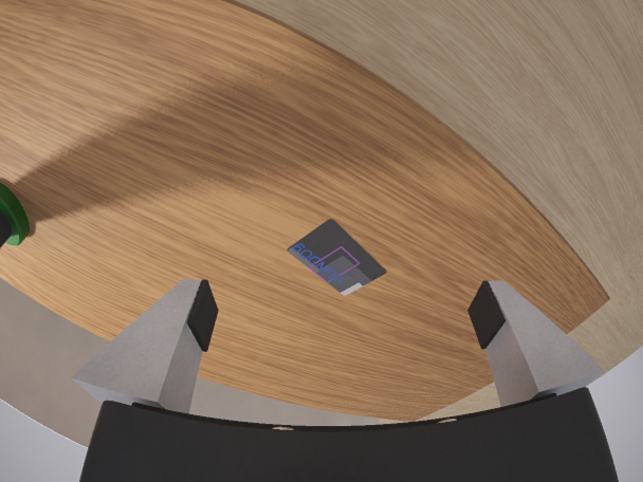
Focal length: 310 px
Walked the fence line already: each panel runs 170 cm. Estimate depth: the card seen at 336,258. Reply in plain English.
Roughly 28.3 cm from the viewpoint.
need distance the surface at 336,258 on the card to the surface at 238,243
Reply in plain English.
They're about 9.2 cm apart.
